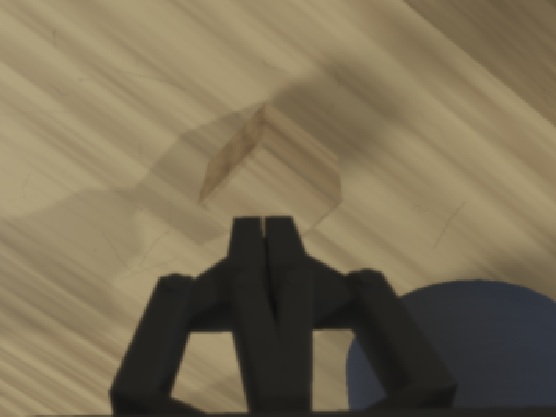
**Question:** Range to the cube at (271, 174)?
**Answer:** around 181 millimetres

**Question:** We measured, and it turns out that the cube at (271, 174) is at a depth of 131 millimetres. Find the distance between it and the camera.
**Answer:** 131 millimetres

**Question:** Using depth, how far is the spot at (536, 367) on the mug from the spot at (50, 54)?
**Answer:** around 126 millimetres

